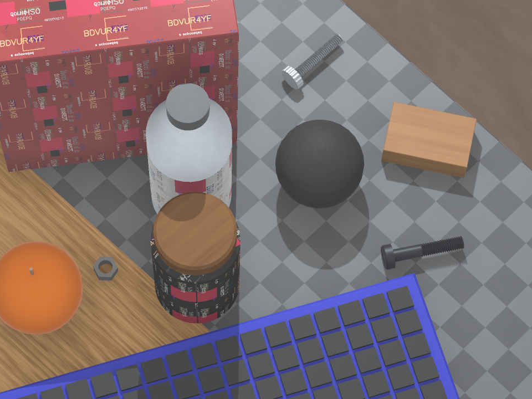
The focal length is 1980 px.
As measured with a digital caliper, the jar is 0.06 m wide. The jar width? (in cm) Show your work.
Real size ≈ 6.0 cm (from the question)
No estimate is needed, so the answer is 6.0 cm.
